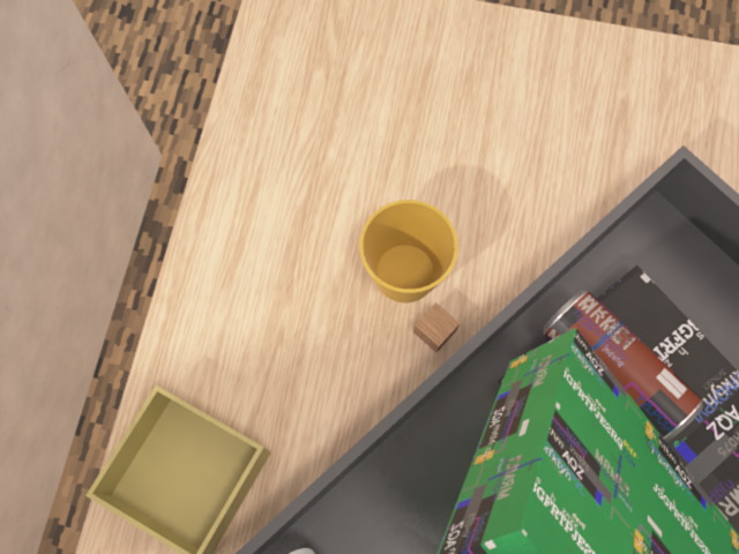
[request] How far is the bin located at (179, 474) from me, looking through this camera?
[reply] 27 inches
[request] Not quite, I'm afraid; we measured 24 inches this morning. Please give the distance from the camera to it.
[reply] 24 inches
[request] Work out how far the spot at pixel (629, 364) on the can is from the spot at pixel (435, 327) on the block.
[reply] 5.8 inches
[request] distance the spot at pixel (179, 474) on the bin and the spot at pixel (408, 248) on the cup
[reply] 10.2 inches
